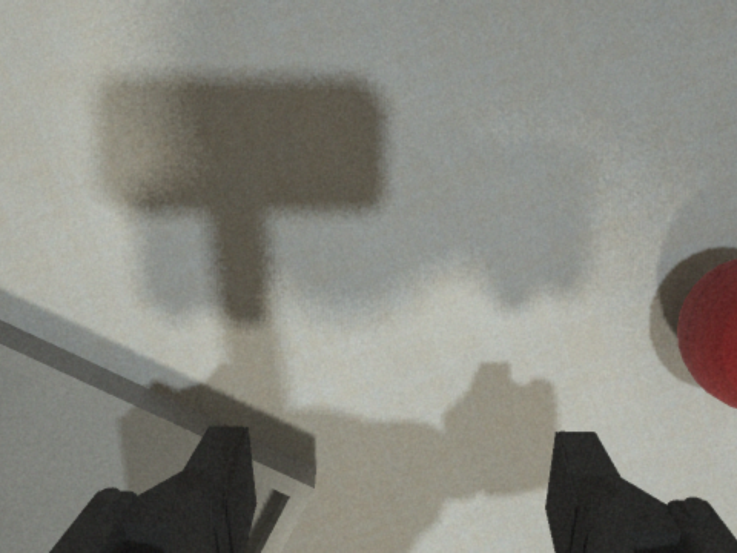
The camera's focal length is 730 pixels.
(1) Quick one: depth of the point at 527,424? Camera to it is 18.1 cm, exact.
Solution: 18.1 cm
